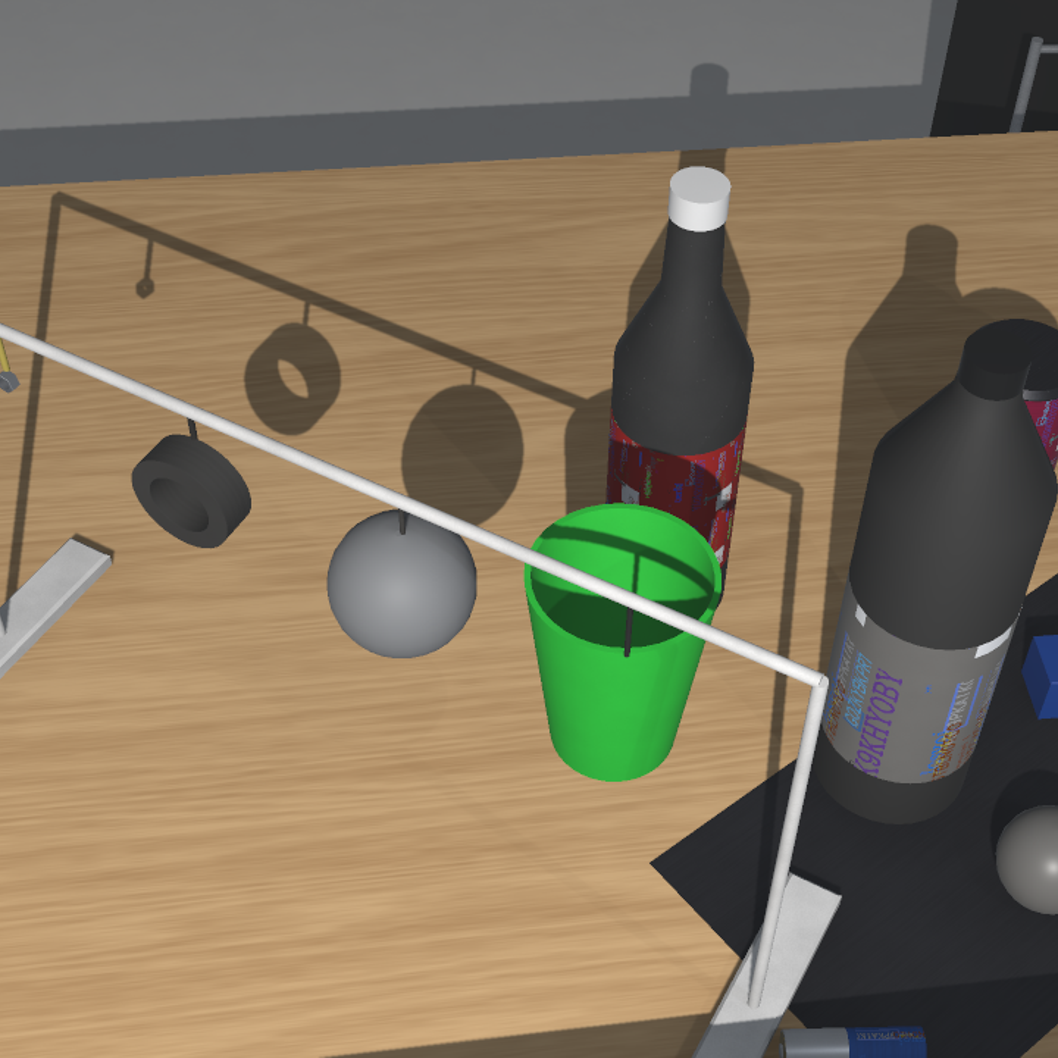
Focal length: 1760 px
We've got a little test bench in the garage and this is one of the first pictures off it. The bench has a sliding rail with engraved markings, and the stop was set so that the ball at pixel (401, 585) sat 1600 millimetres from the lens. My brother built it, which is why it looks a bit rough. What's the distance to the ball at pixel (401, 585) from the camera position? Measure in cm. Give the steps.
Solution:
Depth = 160.0 cm, as given
There's nothing to calculate: the depth is 160.0 cm.
